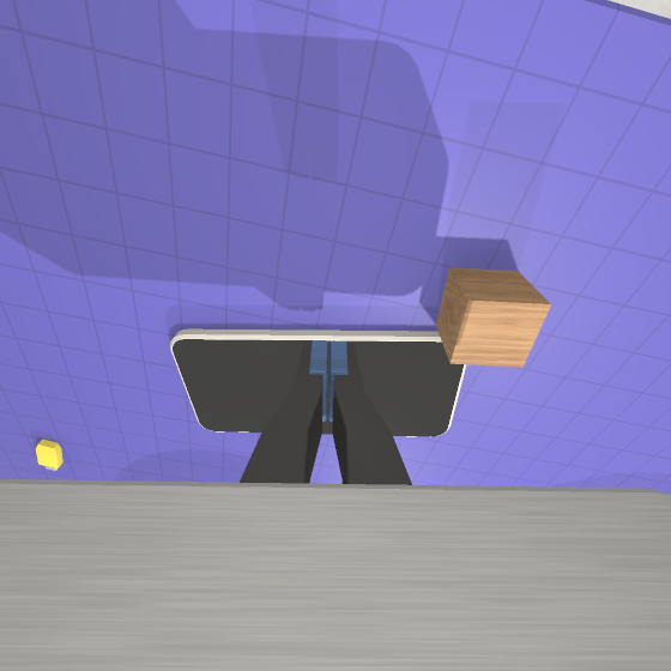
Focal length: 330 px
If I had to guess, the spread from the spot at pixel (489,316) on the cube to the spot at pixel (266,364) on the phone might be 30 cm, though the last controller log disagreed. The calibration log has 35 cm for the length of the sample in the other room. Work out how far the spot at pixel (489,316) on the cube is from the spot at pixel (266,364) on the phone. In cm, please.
11.2 cm
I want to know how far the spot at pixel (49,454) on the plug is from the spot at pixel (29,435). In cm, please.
2 cm
